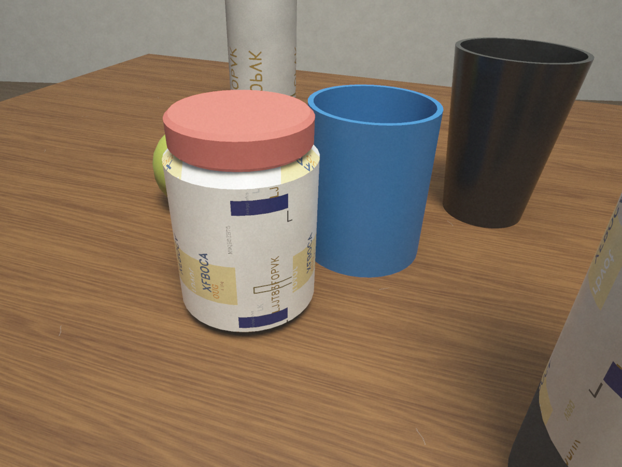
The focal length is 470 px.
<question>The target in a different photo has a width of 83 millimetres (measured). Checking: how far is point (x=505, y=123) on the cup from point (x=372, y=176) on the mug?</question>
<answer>Measured point to point, point (x=505, y=123) on the cup and point (x=372, y=176) on the mug are 98 millimetres apart.</answer>
